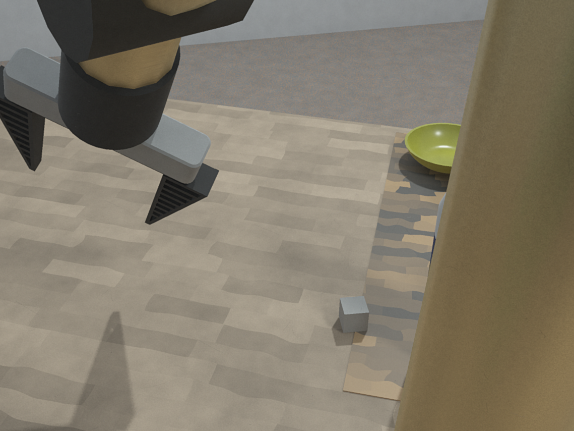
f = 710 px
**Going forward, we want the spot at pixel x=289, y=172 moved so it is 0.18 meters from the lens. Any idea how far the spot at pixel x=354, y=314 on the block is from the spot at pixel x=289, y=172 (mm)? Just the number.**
270

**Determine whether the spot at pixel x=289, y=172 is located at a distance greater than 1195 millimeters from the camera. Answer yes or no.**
No

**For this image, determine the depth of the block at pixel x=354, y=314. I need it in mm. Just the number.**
592

